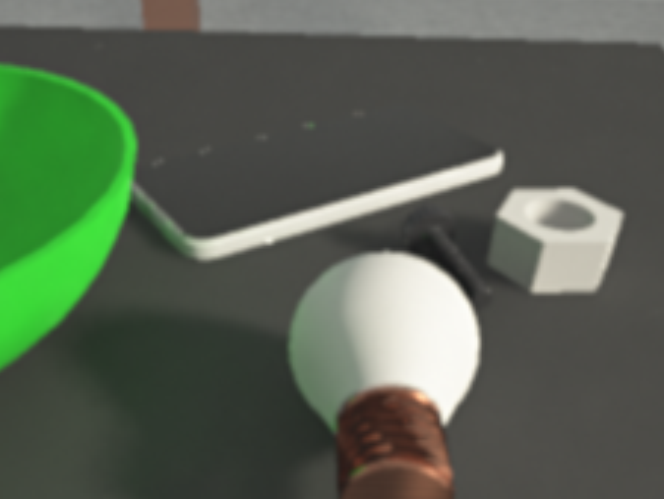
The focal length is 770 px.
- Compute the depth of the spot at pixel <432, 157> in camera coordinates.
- 362 mm.
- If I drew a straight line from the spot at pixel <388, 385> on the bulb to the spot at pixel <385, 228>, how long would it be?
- 146 mm.
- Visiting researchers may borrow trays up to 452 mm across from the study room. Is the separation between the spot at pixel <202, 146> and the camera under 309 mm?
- No.
